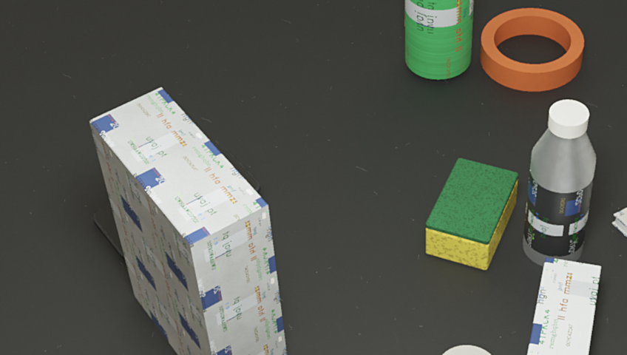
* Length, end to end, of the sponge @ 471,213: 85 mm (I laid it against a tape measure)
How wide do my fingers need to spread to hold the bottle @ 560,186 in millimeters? Approximately 46 mm
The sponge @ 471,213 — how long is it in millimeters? 85 mm
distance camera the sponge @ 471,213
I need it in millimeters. Approximately 937 mm
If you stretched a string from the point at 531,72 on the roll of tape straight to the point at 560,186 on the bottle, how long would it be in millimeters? Approximately 217 mm
